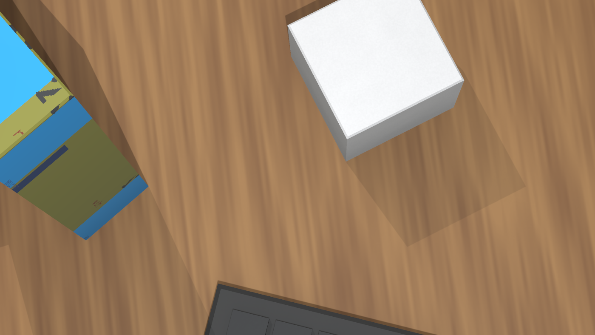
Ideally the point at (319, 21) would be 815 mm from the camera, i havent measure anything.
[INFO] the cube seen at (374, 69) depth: 581 mm
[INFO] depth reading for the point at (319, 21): 586 mm
